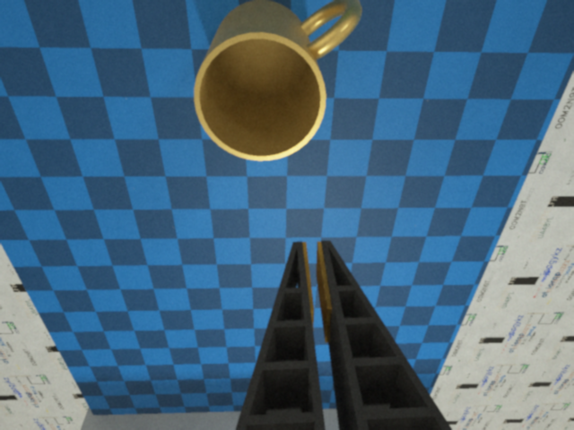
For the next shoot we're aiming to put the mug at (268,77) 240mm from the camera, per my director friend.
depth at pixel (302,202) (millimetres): 386
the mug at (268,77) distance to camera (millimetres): 310
